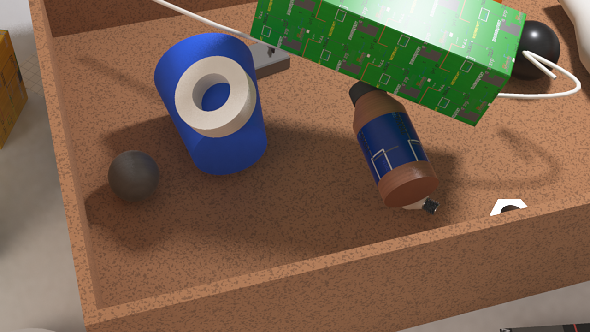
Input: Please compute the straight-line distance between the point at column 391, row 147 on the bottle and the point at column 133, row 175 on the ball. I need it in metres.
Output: 0.21m.
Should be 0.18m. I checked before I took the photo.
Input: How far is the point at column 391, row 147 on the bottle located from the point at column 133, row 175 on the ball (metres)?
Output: 0.18m.
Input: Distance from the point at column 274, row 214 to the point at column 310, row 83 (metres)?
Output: 0.13m.
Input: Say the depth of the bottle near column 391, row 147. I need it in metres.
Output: 0.61m.
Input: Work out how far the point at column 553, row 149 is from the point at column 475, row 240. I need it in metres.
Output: 0.2m.
